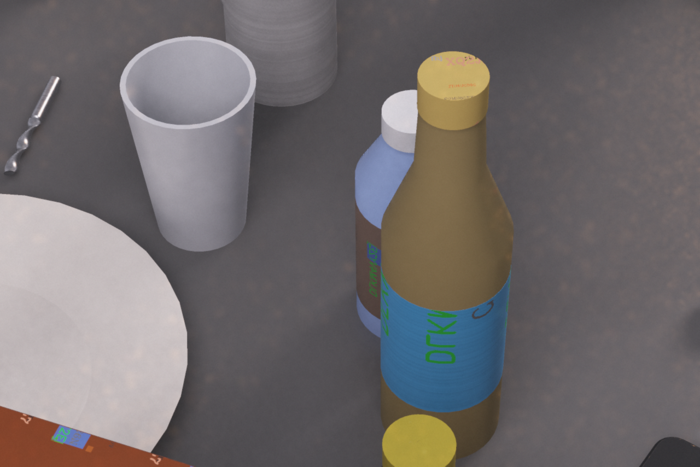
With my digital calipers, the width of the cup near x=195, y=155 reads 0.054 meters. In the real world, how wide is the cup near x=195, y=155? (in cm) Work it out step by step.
True size ≈ 5.4 cm (your figure)
So the width is 5.4 cm.
